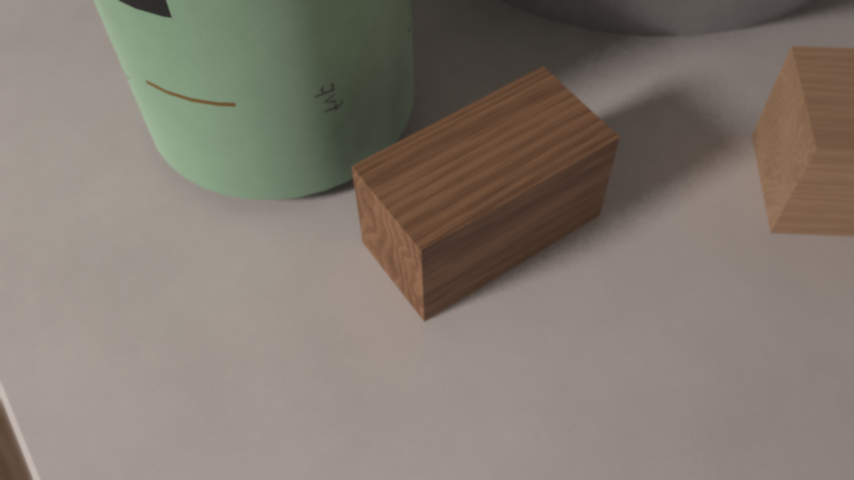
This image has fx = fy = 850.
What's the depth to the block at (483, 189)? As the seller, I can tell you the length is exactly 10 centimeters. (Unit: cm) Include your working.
Physical span ≈ 10.0 cm, as given
Endpoints: (371, 254), (597, 117)
Span in the image = √((597 - 371)² + (254 - 117)²) = 264 px
Depth = focal length · physical span / span in the image = 850 · 10.0 / 264 = 32.2 cm
